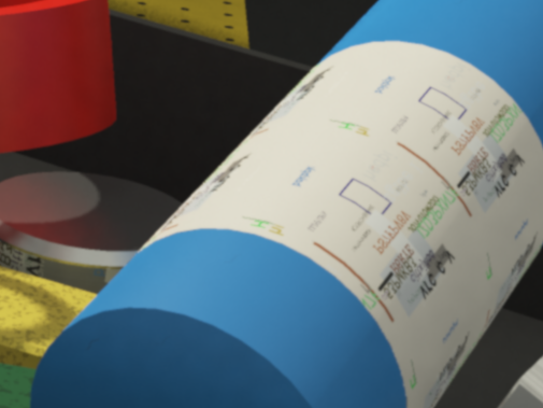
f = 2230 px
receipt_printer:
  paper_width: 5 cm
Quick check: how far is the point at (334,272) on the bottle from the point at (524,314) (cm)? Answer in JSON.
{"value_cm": 33.1}
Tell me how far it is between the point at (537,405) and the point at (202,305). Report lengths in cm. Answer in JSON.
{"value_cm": 10.8}
